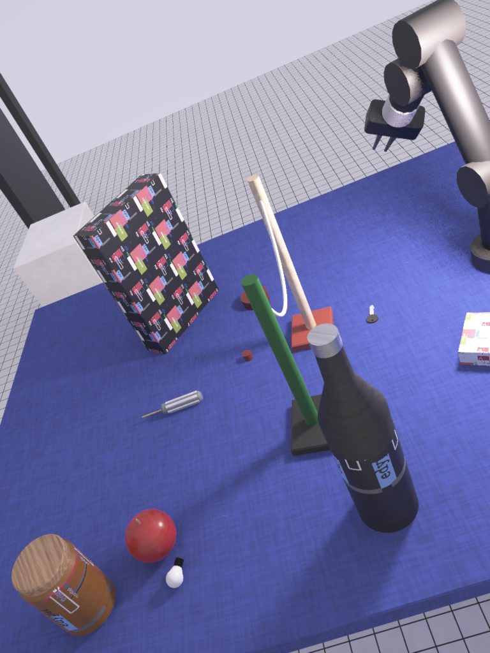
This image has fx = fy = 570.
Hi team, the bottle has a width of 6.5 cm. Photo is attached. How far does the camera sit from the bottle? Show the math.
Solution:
True size ≈ 6.5 cm (as stated)
Edges: (326, 442), (390, 414)
Apparent size = sqrt((390 - 326)^2 + (442 - 414)^2) = 70 px
Depth = focal length * true size / apparent size = 570 * 6.5 / 70 = 52.9 cm
